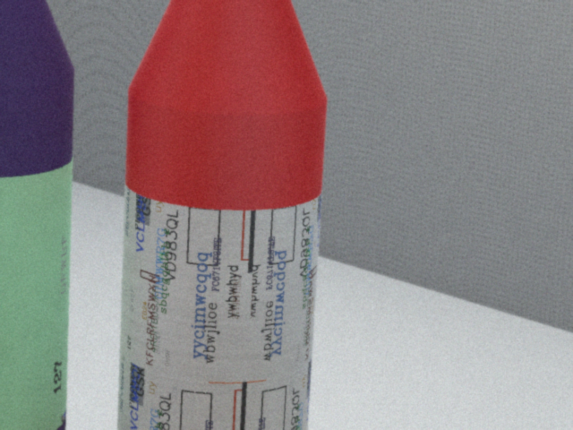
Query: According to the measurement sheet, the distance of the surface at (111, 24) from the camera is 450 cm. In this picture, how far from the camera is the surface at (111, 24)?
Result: 450 cm
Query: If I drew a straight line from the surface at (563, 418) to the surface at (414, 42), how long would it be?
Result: 97.8 cm
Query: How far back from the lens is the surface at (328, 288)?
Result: 391.3 cm
